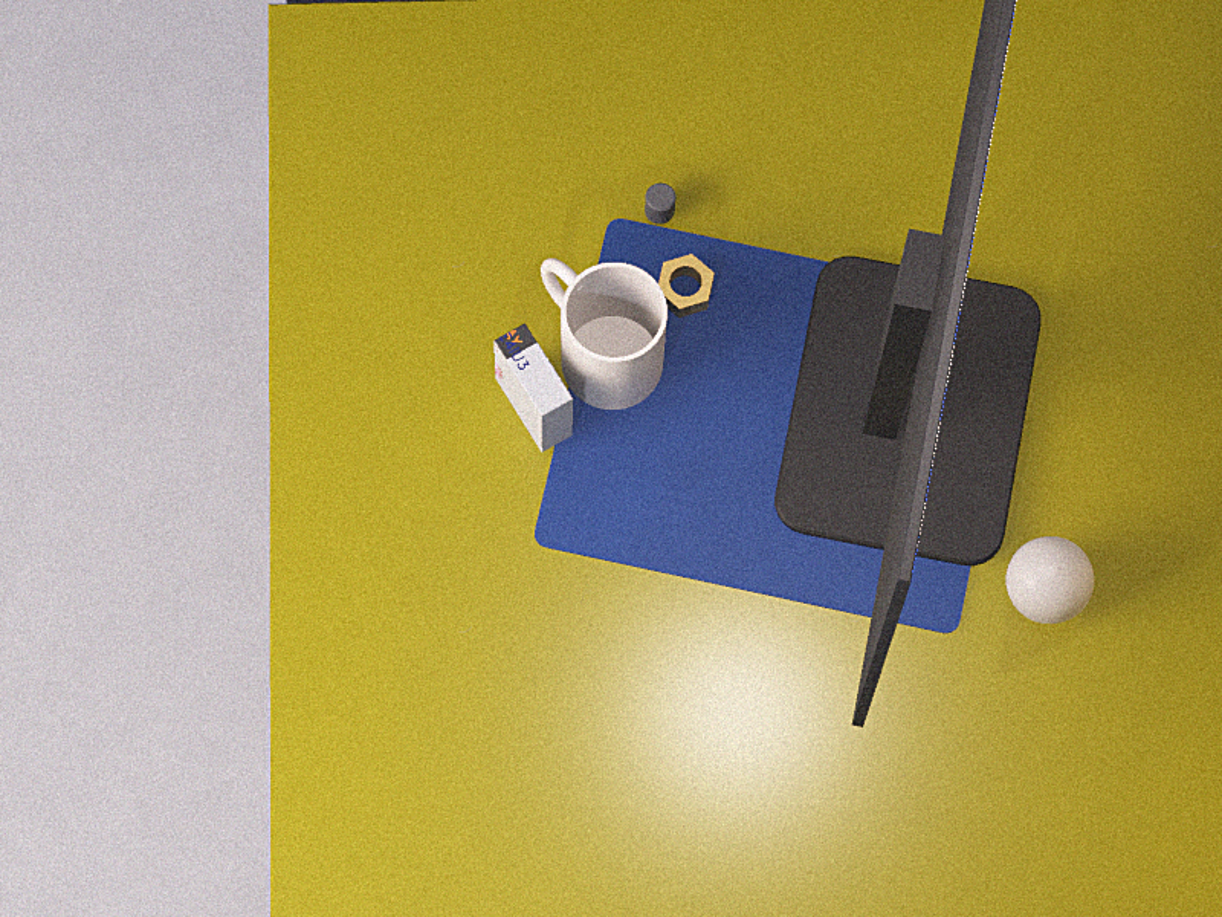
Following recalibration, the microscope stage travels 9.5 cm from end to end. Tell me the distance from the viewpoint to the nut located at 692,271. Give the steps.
Real size: about 3.9 cm
Edges: (663, 292), (712, 277)
Size in the image = sqrt((712 - 663)^2 + (292 - 277)^2) = 51 px
Focal length: about 3630 px
Depth = focal length * real size / size in the image = 3630 * 3.9 / 51 = 277.6 cm
